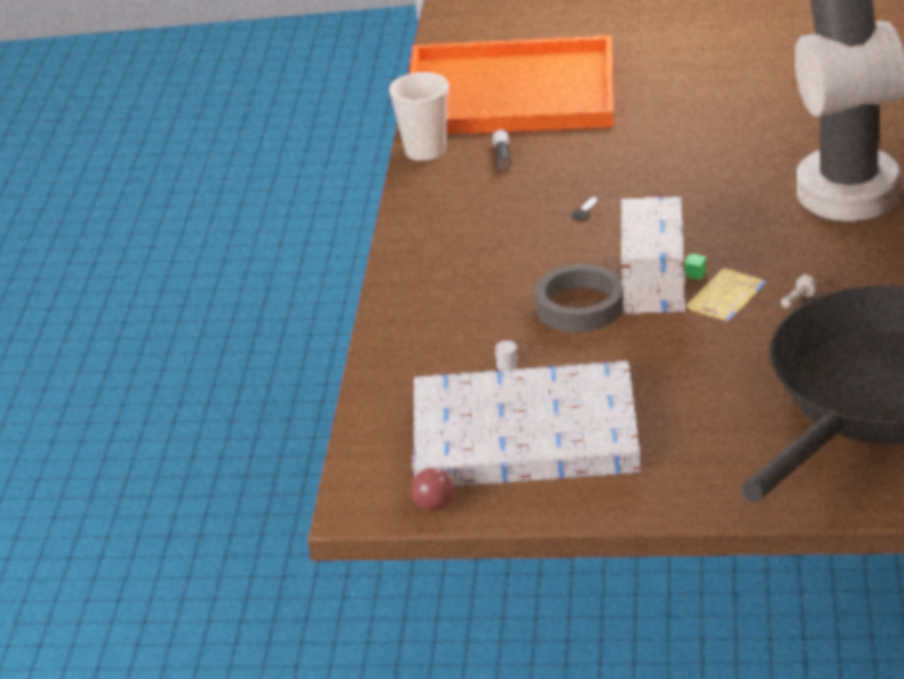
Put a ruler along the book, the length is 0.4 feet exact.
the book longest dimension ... 0.4 feet
